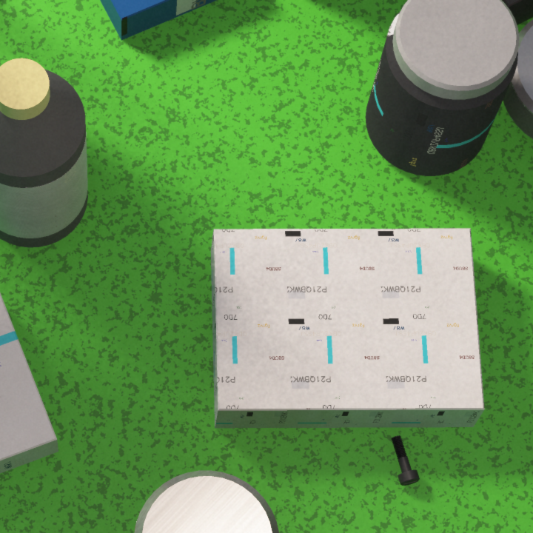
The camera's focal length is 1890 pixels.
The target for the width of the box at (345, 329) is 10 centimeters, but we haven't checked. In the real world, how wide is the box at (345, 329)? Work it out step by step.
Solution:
Distance ≈ 106.7 cm
Edge pixels: (212, 328), (477, 328)
Apparent span = 477 − 212 = 265 px
Physical span = distance × apparent span ÷ focal length = 106.7 × 265 ÷ 1890 = 15.0 cm
